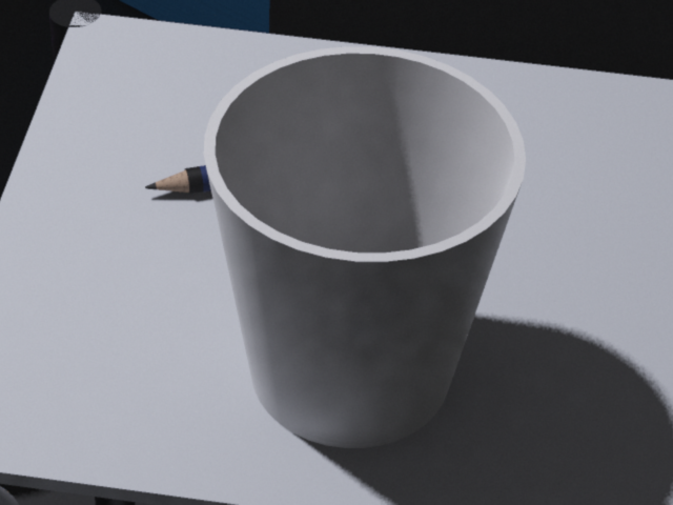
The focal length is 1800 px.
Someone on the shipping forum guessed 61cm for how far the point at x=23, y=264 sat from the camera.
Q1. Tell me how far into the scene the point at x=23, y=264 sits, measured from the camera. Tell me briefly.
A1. 57.1cm from the camera.

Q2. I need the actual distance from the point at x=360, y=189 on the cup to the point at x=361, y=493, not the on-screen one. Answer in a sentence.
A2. It's about 9.1cm.

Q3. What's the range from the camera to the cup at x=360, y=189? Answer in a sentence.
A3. The camera is 53.7cm from the cup at x=360, y=189.

